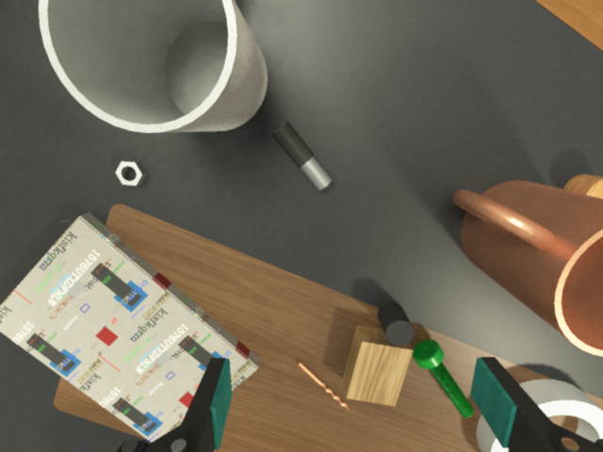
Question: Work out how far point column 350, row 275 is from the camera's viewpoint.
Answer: 271 mm

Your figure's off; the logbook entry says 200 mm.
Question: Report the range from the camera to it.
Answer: 200 mm

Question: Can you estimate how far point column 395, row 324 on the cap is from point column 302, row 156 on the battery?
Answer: 101 mm

